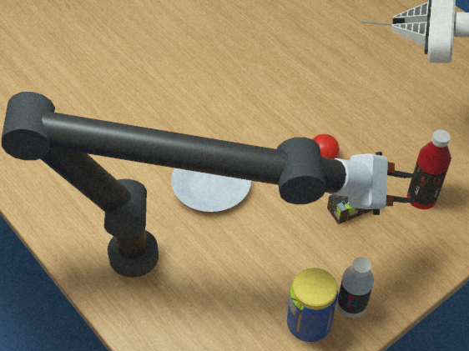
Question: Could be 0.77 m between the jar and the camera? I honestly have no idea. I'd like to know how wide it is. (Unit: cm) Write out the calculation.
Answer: Distance ≈ 123.9 cm
Edge pixels: (288, 301), (335, 308)
Size in the image = √((335 - 288)² + (308 - 301)²) = 48 px
Focal length ≈ 780 px
Physical size = distance × size in the image / focal length = 123.9 × 48 / 780 = 7.6 cm
